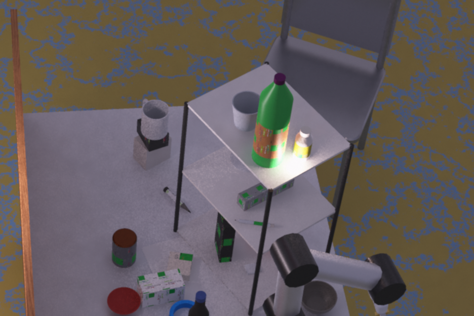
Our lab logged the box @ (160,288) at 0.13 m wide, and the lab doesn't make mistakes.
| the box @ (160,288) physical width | 0.13 m. |
